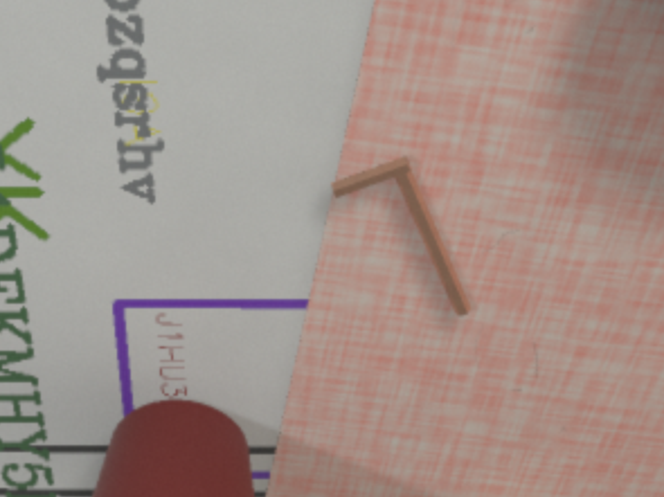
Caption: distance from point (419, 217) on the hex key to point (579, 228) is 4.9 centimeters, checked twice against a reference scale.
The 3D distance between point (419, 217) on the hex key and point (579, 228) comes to 4.9 centimeters.
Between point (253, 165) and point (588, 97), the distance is 9.6 centimeters.
